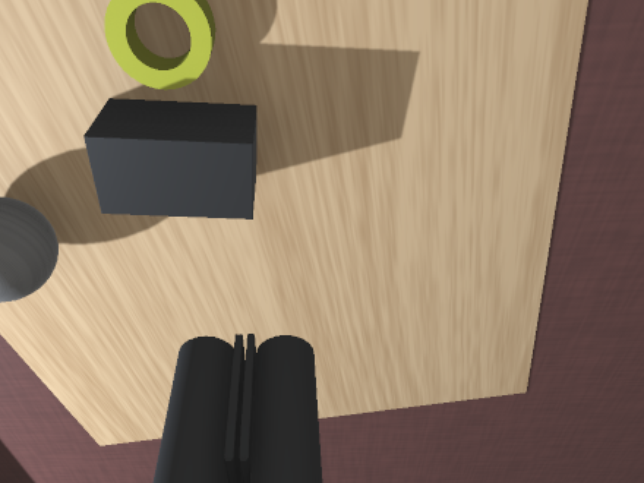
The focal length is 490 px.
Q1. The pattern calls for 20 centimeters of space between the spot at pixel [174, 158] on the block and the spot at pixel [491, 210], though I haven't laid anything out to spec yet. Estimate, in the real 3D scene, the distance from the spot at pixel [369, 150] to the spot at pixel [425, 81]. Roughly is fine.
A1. 5 centimeters

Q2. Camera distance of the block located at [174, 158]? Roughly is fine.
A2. 25 centimeters

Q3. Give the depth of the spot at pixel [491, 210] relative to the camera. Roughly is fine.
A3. 35 centimeters

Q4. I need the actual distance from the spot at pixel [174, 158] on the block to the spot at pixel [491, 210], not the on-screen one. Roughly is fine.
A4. 21 centimeters

